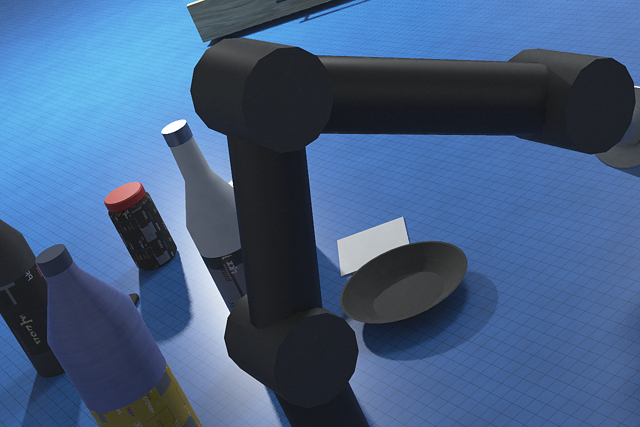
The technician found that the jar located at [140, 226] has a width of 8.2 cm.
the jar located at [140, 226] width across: 8.2 cm.
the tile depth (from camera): 183.3 cm.
